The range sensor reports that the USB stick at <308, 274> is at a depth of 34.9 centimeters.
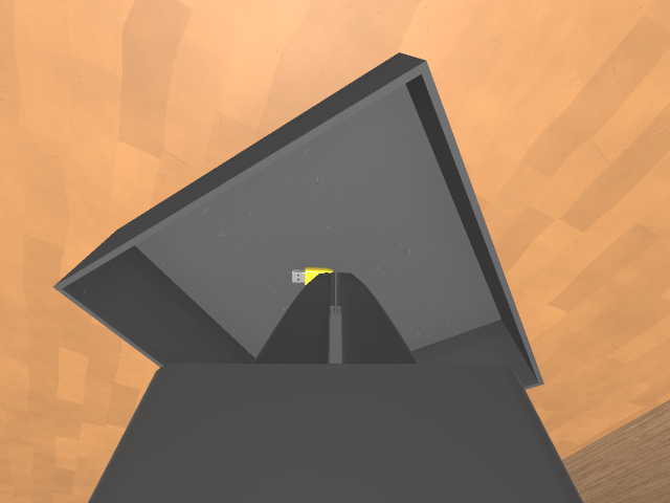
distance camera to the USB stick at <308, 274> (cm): 34.9
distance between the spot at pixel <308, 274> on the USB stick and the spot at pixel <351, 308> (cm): 18.2
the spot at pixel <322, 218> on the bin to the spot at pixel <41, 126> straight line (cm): 25.1
